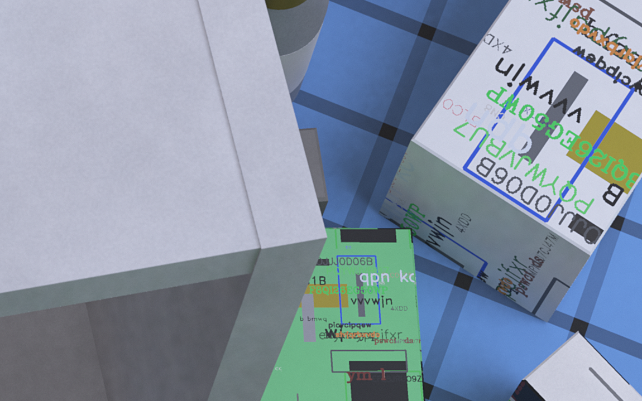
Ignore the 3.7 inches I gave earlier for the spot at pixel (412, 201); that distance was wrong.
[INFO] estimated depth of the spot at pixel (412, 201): 39.6 inches.
